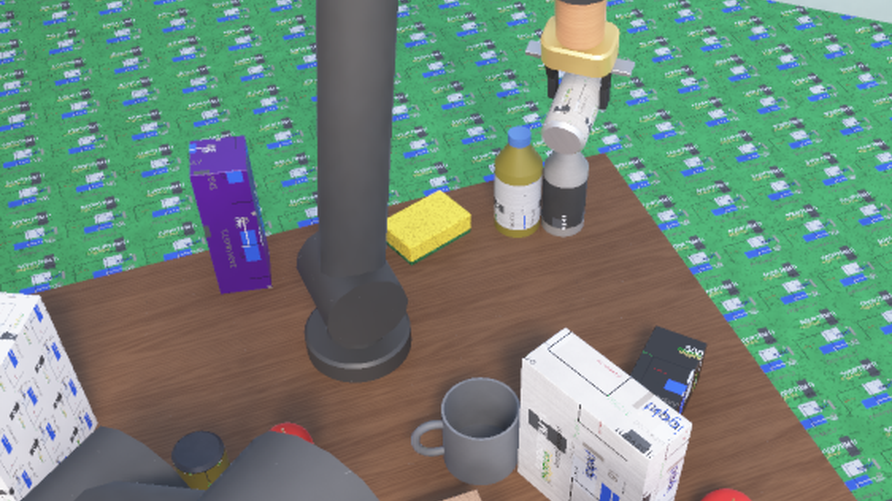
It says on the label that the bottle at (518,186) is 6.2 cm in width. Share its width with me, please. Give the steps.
Physical size = 6.2 cm (given)
So the width is 6.2 cm.
